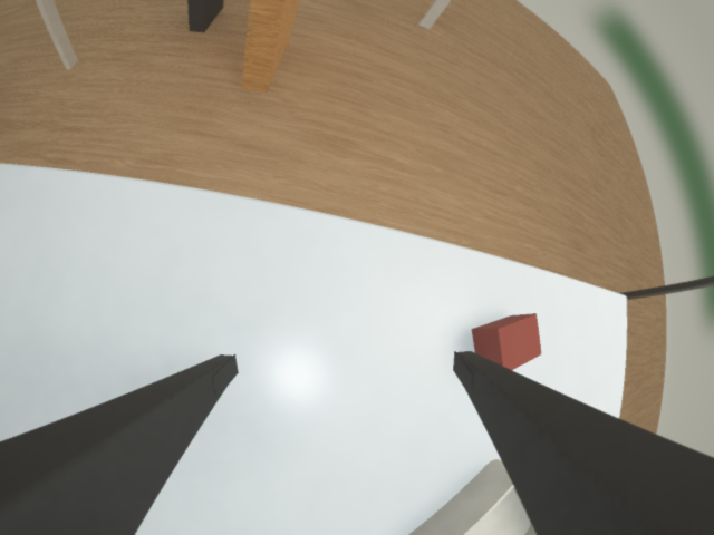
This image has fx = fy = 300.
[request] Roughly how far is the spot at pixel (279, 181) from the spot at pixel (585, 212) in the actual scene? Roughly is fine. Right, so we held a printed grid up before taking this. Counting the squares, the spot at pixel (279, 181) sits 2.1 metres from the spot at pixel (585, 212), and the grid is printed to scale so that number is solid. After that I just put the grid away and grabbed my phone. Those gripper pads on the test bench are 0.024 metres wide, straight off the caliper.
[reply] 2.1 metres.
